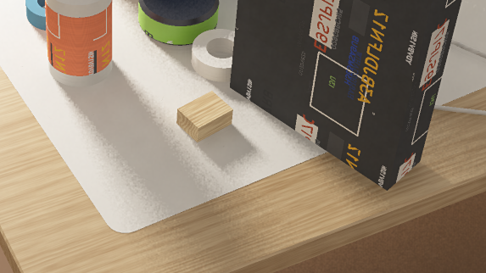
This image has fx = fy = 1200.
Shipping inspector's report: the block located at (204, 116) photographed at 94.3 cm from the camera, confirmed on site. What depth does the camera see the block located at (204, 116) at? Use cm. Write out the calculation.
Depth = 94.3 cm, as given
No estimate is needed, so the answer is 94.3 cm.
